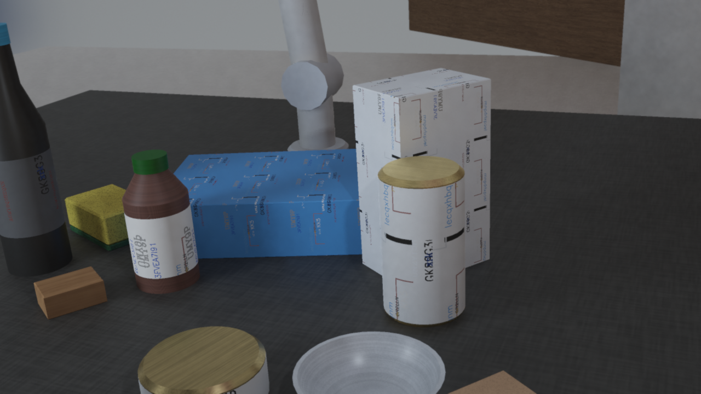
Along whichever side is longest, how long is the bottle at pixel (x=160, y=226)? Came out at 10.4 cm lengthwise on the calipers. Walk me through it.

Real span = 10.4 cm (as stated)
Answer: 10.4 cm
